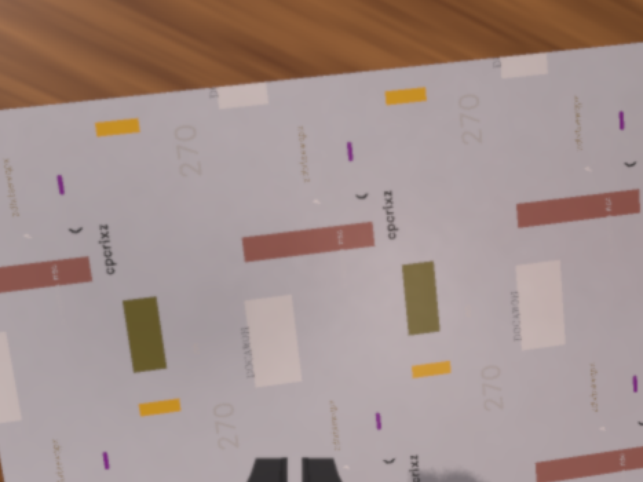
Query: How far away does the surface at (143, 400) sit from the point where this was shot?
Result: ~20.9 centimetres.
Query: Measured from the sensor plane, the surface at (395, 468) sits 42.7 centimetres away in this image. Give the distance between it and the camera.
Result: 42.7 centimetres.
